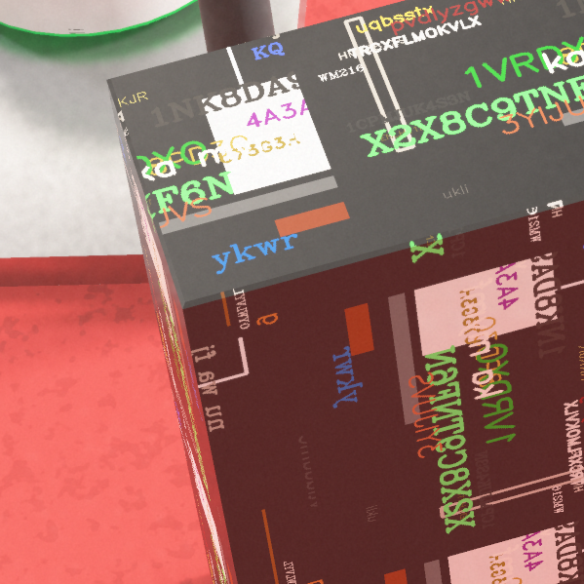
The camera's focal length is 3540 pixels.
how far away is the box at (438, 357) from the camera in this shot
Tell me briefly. The box at (438, 357) has a depth from the camera of 66.4 centimetres.
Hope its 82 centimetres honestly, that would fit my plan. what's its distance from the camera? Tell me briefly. In camera coordinates, the box at (438, 357) has a depth of 66.4 centimetres.
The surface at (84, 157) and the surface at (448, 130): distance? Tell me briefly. The straight-line distance between the surface at (84, 157) and the surface at (448, 130) is 22.8 centimetres.
